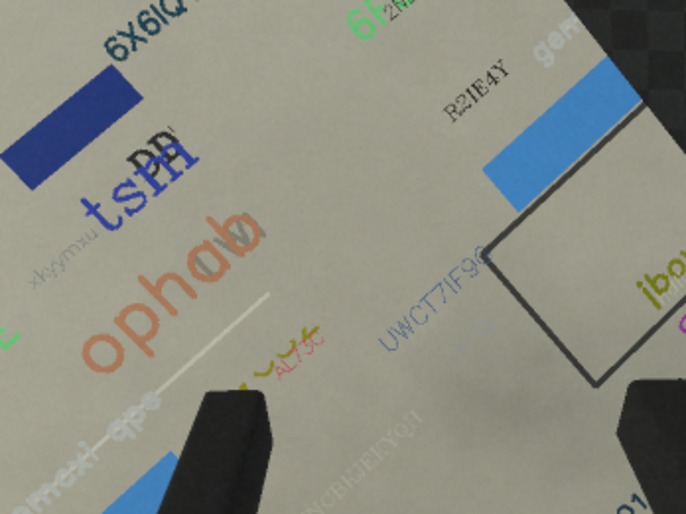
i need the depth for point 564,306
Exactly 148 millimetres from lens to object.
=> 148 millimetres
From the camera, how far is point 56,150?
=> 142 millimetres
